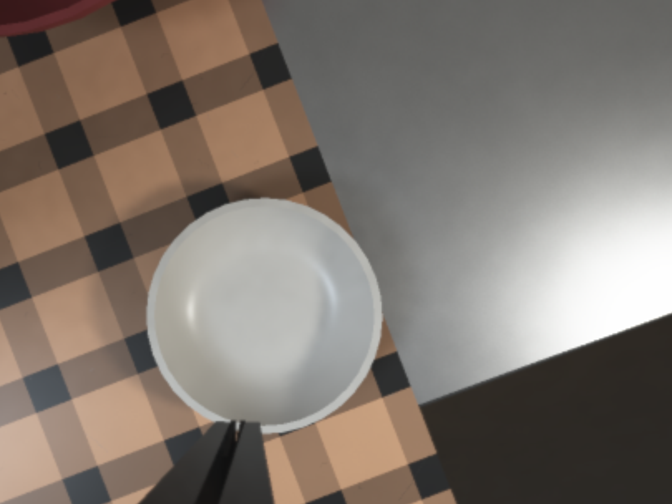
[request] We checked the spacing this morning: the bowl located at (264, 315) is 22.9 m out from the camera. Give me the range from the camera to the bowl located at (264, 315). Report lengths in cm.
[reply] Roughly 22.9 cm. The 22.9 m figure must have the wrong number or unit.
